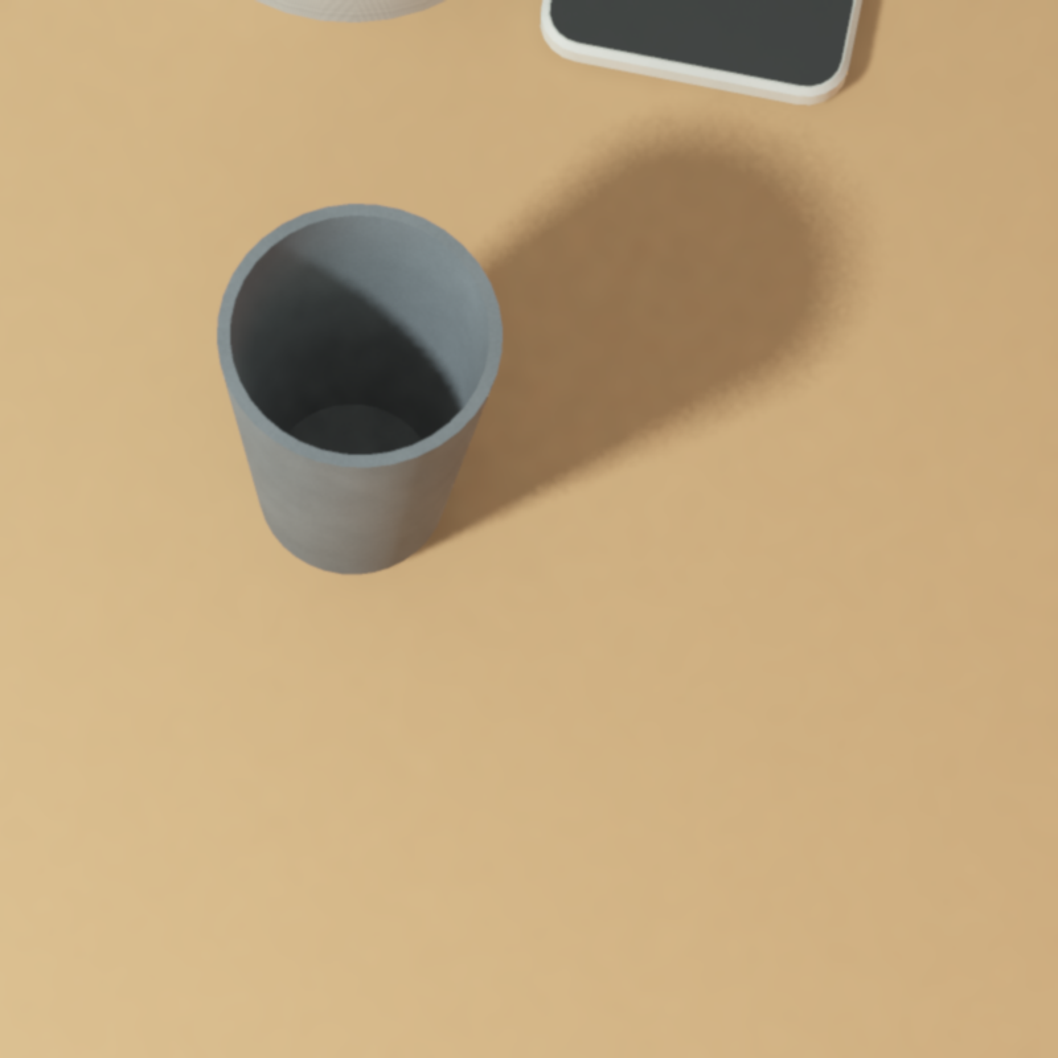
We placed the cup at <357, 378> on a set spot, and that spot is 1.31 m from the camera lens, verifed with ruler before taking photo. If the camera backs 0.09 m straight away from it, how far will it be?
1.4 m.

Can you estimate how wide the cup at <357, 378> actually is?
0.05 m.

